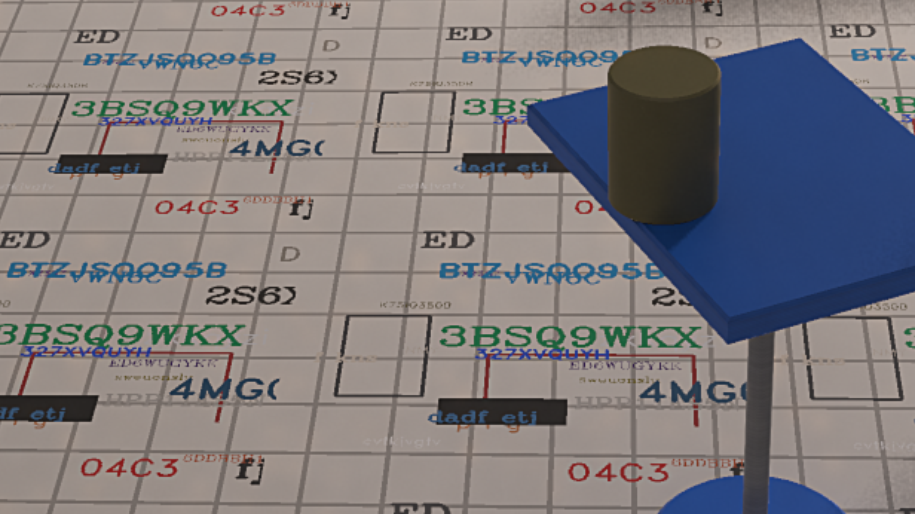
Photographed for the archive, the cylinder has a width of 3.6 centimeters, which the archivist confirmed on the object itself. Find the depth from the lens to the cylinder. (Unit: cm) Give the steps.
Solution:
True size = 3.6 cm (from the question)
Opposite edges: (608, 135), (719, 135)
Size in the image = 719 - 608 = 111 px
Focal length ≈ 2530 px
Depth = focal length · true size / size in the image = 2530 · 3.6 / 111 = 82.1 cm
